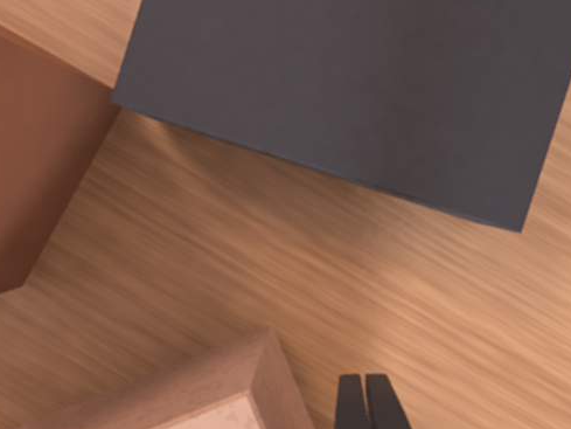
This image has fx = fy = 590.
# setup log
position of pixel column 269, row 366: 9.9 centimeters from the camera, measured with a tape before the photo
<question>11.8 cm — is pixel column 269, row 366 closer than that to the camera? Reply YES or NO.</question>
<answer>YES</answer>
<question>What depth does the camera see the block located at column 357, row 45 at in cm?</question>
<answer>around 8.9 cm</answer>
